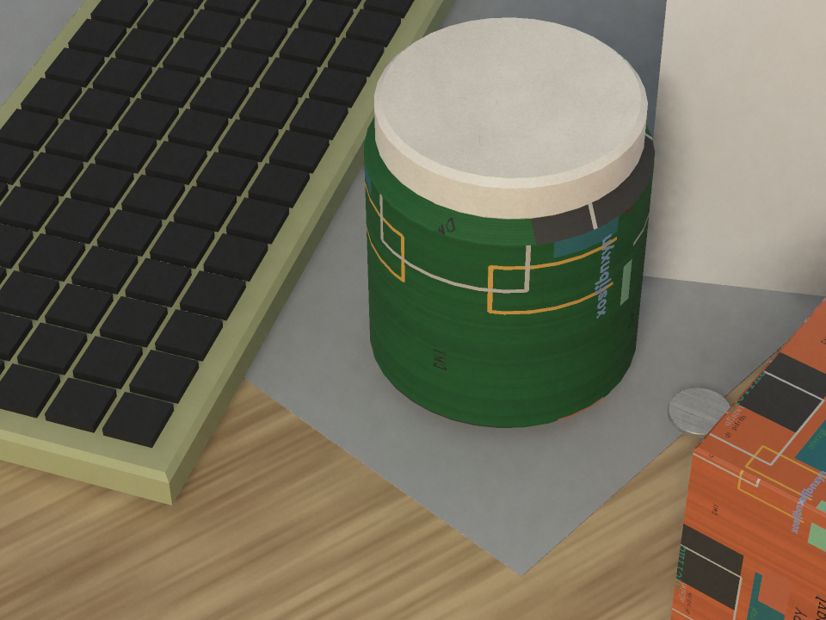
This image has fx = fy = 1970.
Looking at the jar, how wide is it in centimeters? 8.2
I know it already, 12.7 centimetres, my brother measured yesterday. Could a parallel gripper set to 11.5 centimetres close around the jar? No
